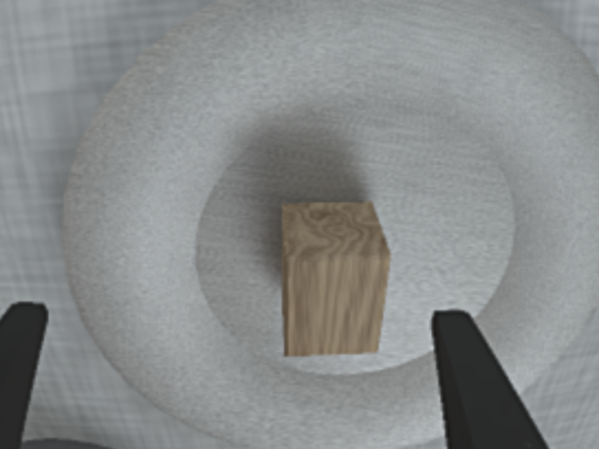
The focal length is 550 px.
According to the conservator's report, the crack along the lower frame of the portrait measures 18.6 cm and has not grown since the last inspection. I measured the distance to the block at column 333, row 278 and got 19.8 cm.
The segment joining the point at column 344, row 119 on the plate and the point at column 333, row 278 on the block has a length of 6.2 cm.
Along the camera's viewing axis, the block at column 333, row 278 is 19.8 cm out.
